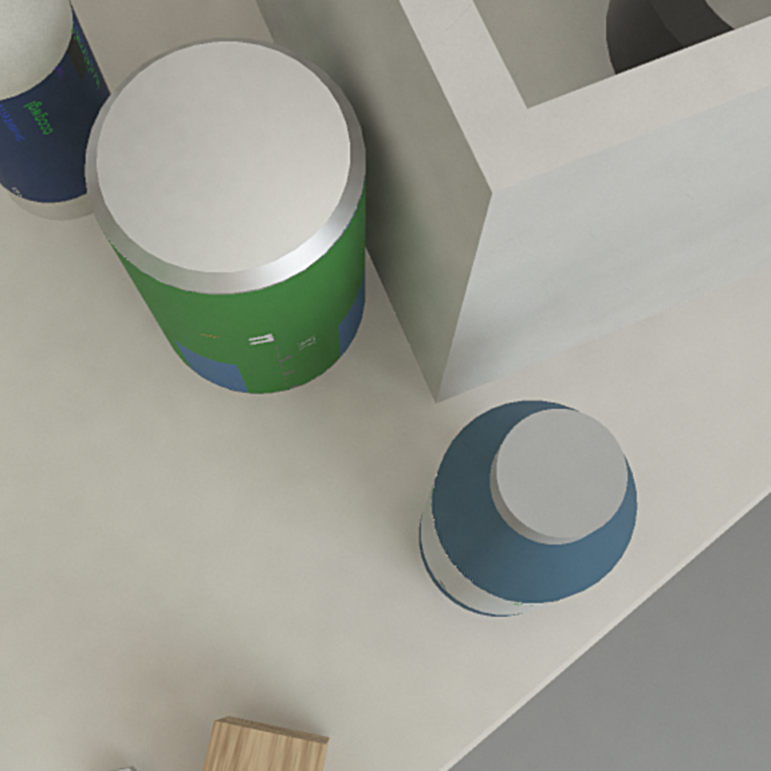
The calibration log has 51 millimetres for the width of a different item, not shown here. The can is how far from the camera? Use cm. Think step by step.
Actual span: about 7.1 cm
Edges: (94, 215), (365, 215)
Span in pixels = 365 - 94 = 271 px
Focal length: about 1060 px
Depth = focal length * actual span / span in pixels = 1060 * 7.1 / 271 = 27.8 cm
